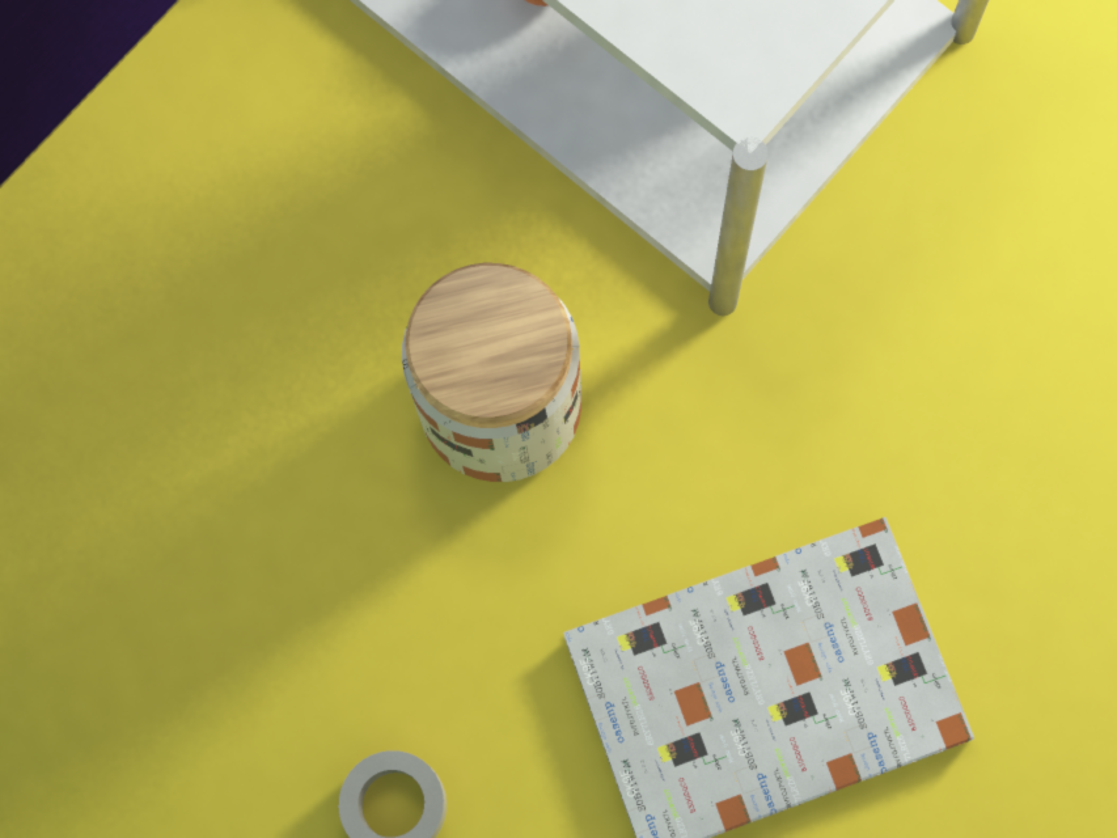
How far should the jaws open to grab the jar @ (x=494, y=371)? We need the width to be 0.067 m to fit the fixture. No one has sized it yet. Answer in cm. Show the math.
Distance: about 93.5 cm
Opposite edges: (403, 372), (579, 372)
Apparent size = 579 - 403 = 176 px
Focal length: about 2040 px
True size = distance * apparent size / focal length = 93.5 * 176 / 2040 = 8.1 cm
